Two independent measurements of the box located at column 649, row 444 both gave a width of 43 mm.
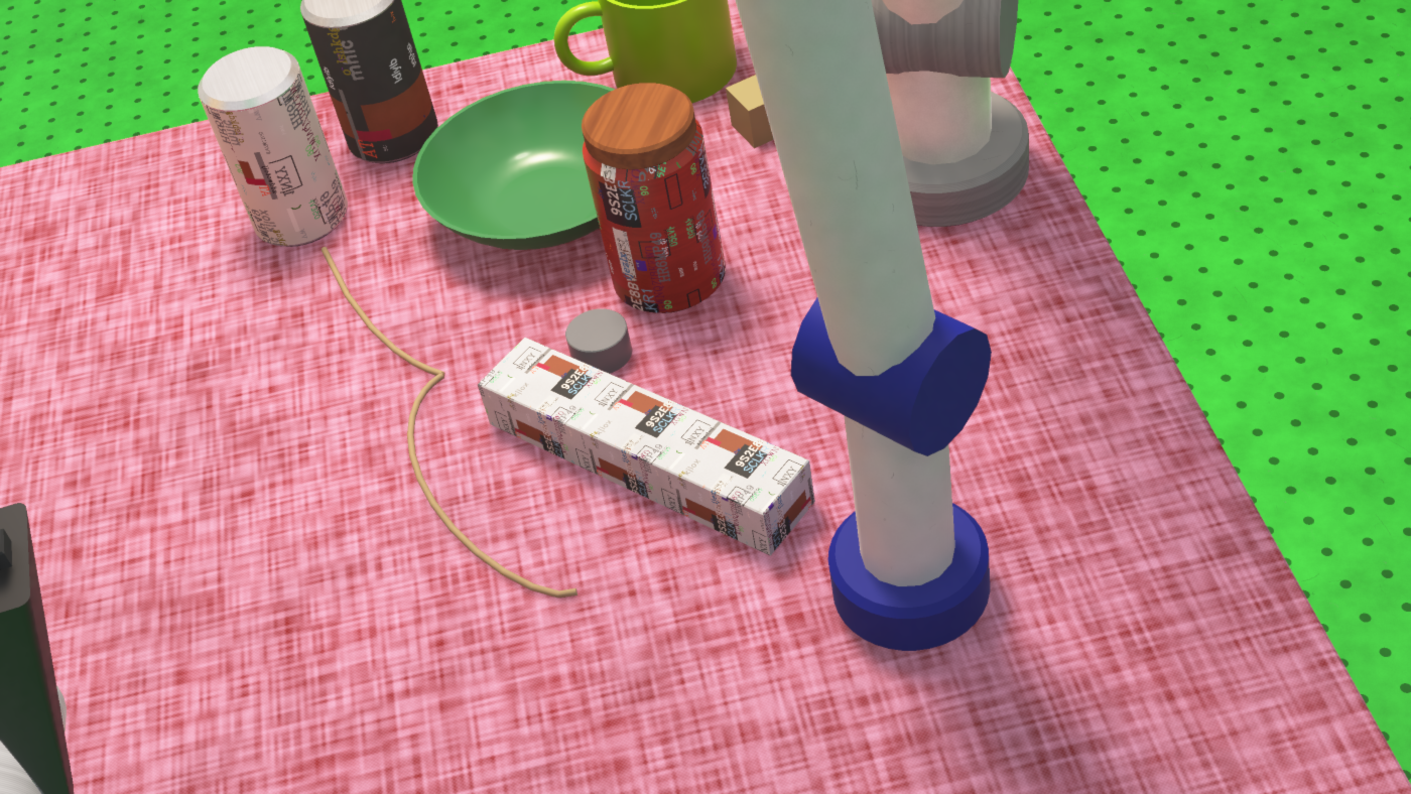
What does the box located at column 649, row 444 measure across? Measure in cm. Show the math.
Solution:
True size = 4.3 cm (your figure)
So the width is 4.3 cm.
